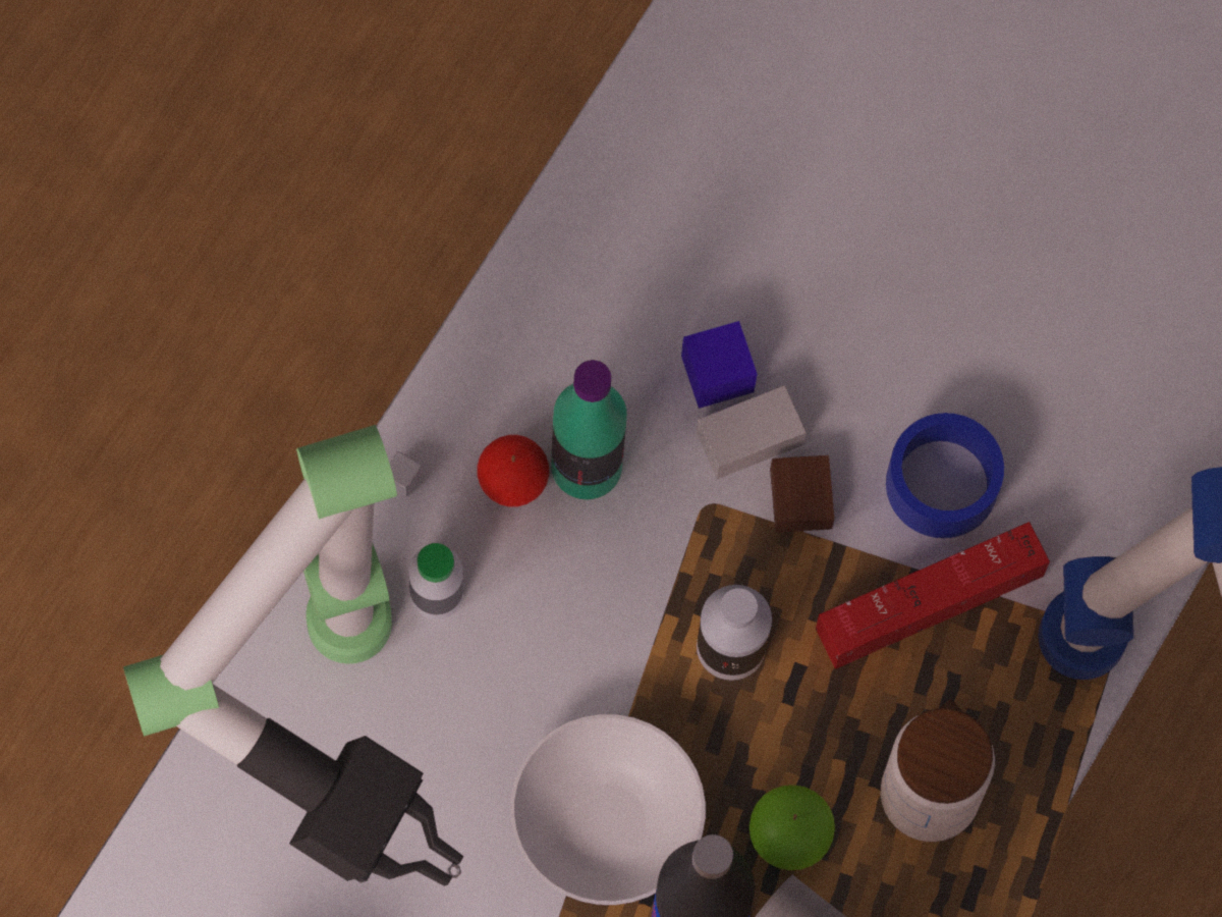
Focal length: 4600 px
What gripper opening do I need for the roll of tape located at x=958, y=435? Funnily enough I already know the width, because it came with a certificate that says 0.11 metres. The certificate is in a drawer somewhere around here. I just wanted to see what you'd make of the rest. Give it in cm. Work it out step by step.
Actual span = 11.0 cm, as given
Answer: 11.0 cm
